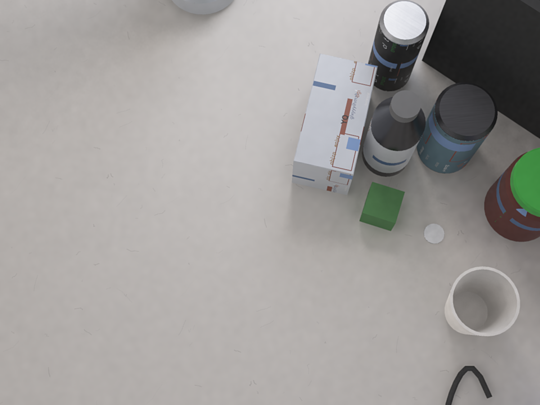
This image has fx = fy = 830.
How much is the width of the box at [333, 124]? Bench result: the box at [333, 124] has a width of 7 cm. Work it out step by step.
Actual span ≈ 7.0 cm (given)
So the width is 7.0 cm.
